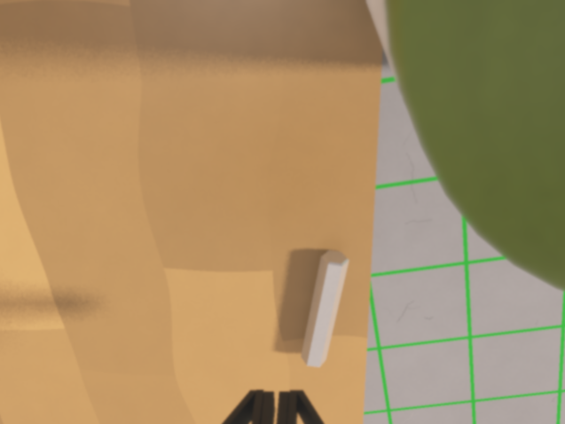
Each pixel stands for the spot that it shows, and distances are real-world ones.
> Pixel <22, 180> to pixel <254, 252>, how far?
About 2.4 in
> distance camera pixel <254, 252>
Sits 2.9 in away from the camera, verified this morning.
2.9 in
